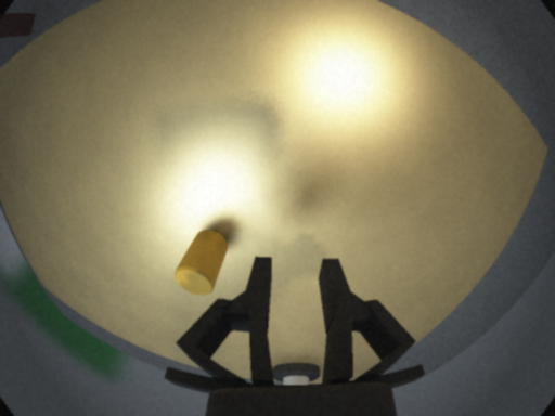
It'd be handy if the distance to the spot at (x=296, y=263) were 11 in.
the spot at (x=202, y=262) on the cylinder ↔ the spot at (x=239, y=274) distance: 2.4 in.
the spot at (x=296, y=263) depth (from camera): 6.6 in.
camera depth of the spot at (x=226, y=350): 10.9 in.
